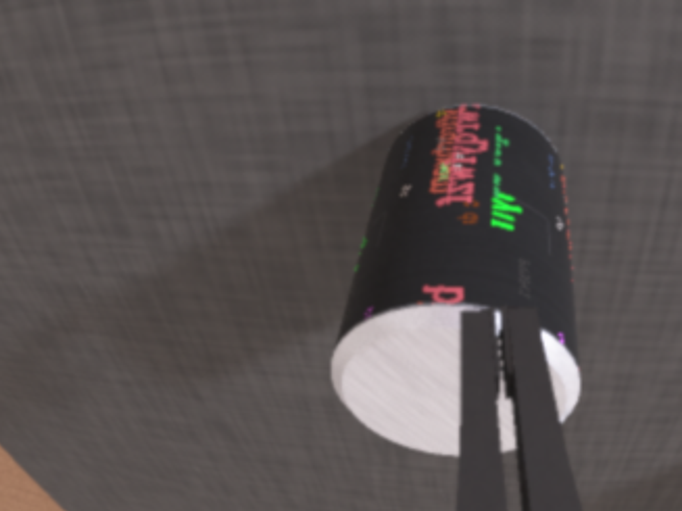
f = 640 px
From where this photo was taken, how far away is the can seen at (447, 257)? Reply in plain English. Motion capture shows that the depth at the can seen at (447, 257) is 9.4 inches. I'll go with the given 9.4 inches.
